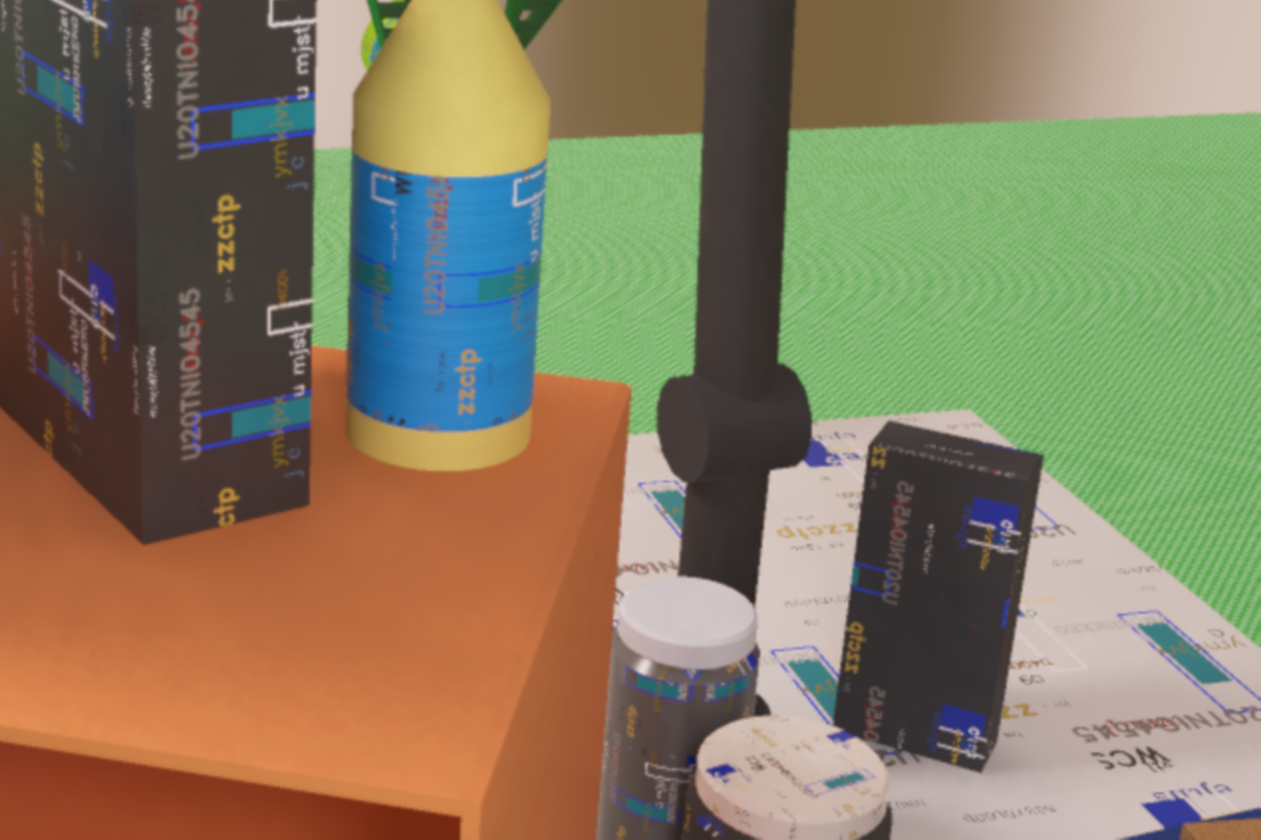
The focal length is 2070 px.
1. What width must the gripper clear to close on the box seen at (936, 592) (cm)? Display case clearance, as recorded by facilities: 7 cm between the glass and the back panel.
8 cm.
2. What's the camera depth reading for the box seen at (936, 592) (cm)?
105 cm.
